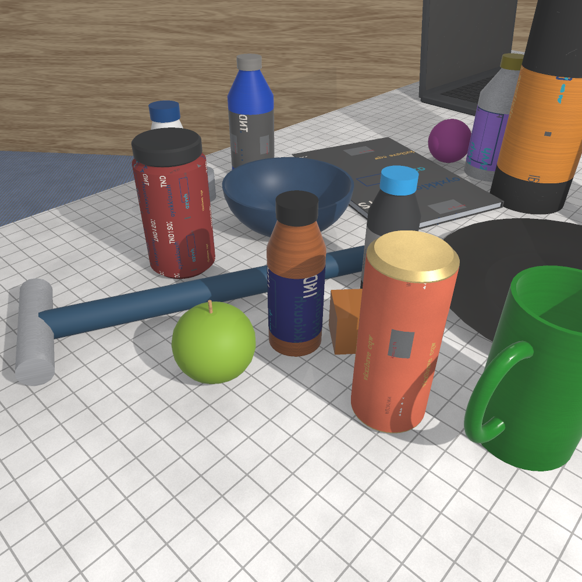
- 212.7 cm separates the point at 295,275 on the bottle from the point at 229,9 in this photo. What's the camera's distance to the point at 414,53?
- 212.1 cm
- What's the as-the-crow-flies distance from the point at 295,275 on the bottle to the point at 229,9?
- 212.7 cm
